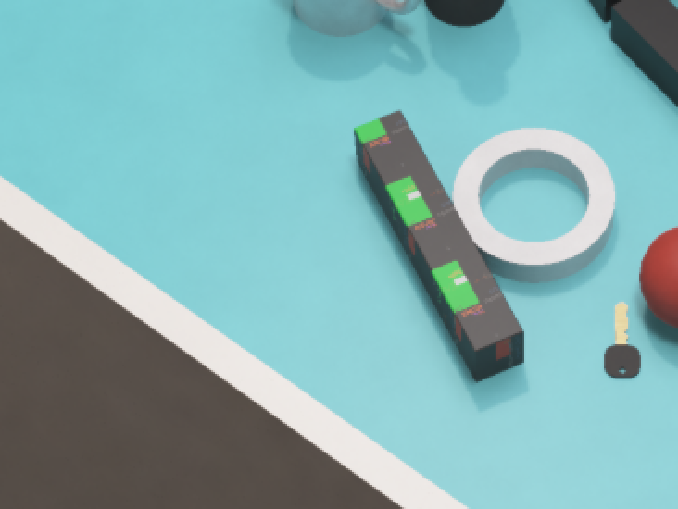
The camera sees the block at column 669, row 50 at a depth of 1.9 m.
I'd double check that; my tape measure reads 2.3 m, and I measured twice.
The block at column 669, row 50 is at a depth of 2.3 m.
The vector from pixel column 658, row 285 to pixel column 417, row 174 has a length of 0.2 m.
